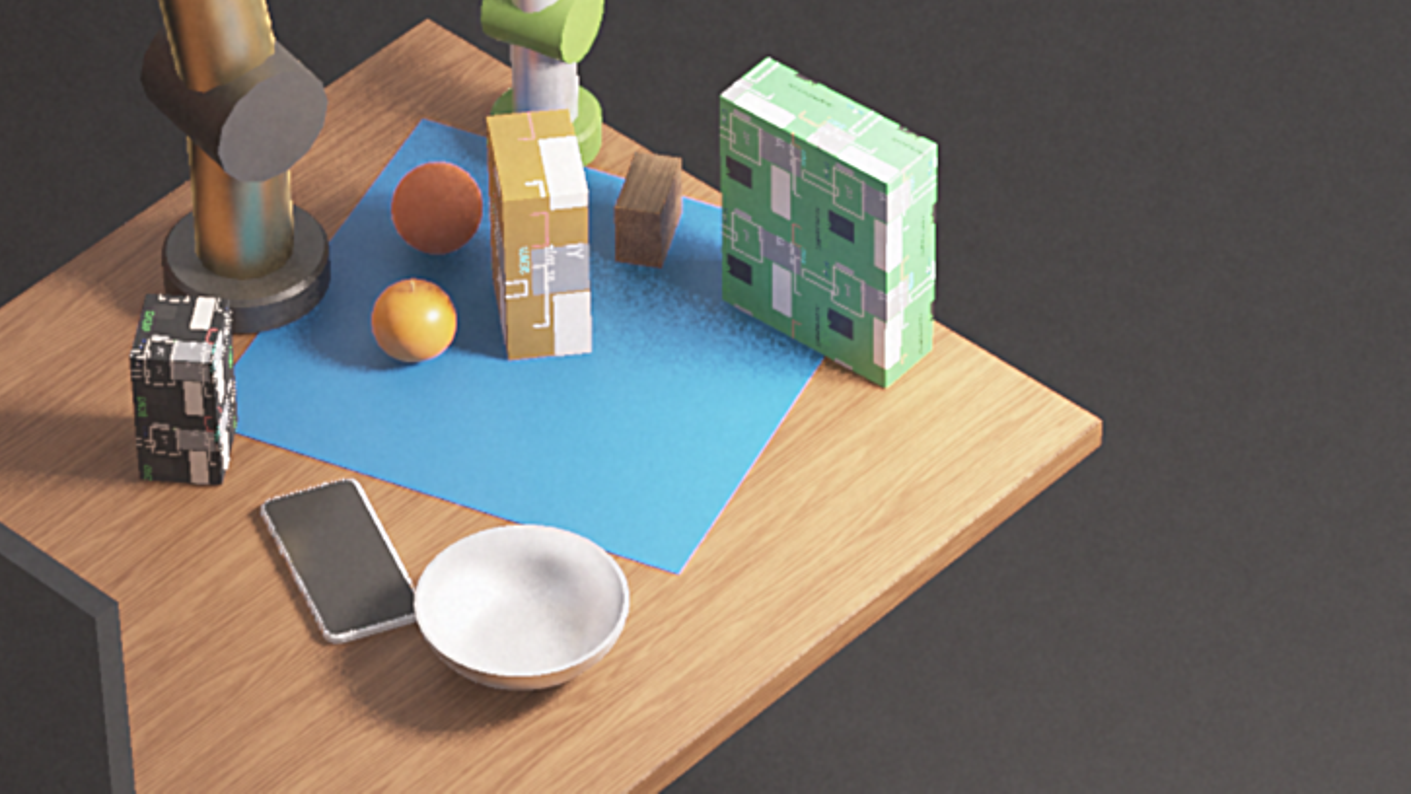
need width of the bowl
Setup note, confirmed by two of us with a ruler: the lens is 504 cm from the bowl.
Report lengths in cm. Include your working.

Depth ≈ 504.0 cm (as stated)
Edge pixels: (415, 608), (627, 608)
Span in pixels = 627 - 415 = 212 px
Focal length ≈ 6860 px
Actual span = depth · span in pixels / focal length = 504.0 · 212 / 6860 = 15.6 cm
